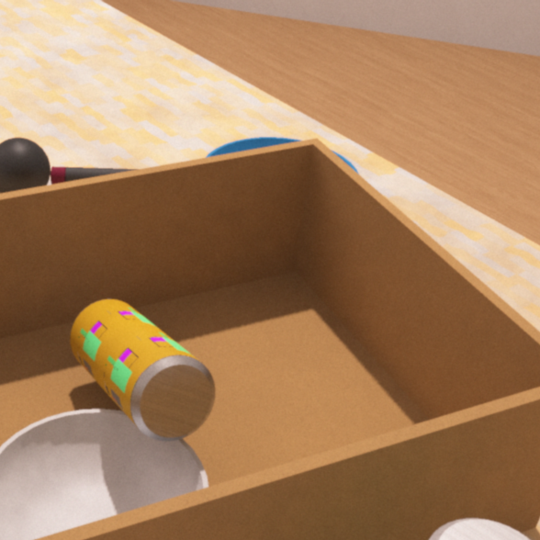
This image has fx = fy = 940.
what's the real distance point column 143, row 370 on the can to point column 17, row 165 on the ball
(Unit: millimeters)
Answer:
About 354 mm.
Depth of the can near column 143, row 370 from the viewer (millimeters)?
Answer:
About 531 mm.
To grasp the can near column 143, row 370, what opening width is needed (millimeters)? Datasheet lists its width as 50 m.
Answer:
That 50 m doesn't fit this picture. I'd estimate 50 mm.
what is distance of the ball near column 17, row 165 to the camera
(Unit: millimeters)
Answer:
About 819 mm.
